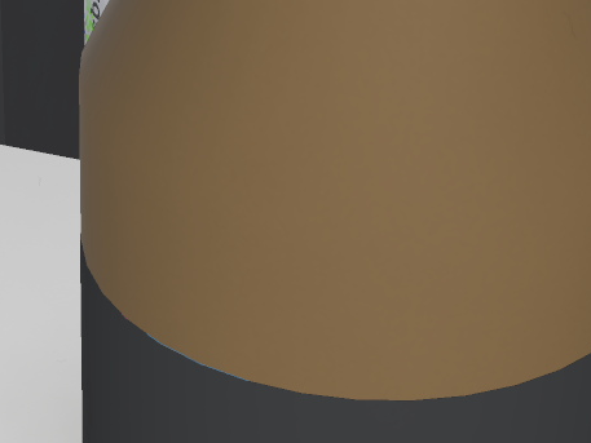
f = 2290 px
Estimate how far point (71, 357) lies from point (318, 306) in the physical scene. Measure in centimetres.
about 24.1 cm
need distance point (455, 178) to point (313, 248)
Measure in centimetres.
about 1.6 cm
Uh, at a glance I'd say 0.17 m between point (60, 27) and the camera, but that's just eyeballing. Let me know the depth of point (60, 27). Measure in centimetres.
about 161.2 cm
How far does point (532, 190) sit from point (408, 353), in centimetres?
about 2.2 cm
